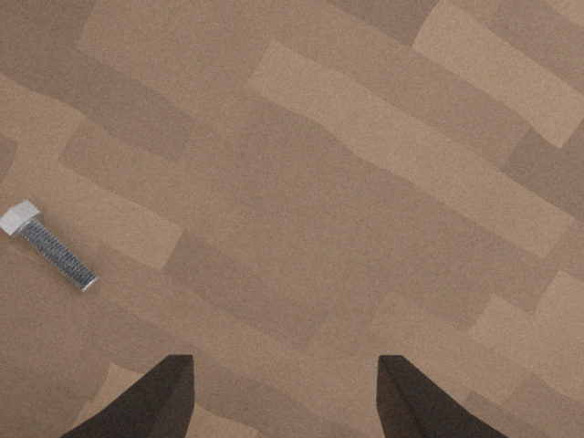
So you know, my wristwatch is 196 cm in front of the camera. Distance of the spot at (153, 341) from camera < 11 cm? no
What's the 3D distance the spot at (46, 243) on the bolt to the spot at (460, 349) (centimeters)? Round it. around 16 cm
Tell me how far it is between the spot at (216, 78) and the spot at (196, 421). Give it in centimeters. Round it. around 14 cm
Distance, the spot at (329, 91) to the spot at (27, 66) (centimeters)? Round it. around 11 cm
